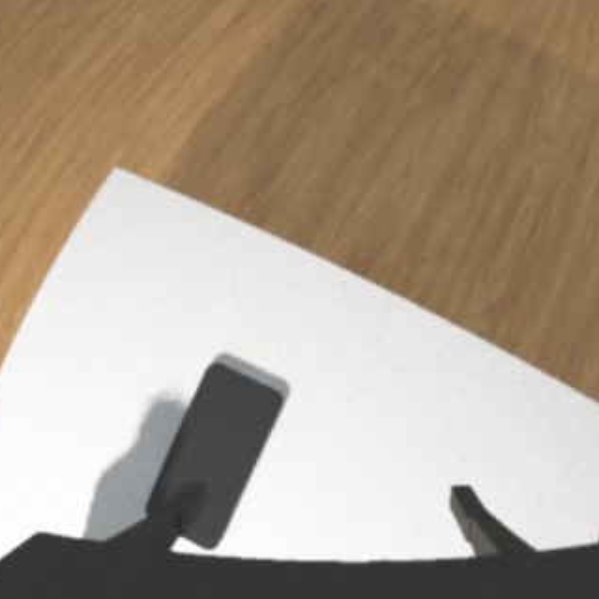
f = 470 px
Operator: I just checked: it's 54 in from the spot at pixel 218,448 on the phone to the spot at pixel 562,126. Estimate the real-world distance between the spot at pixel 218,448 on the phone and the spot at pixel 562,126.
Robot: 54 in
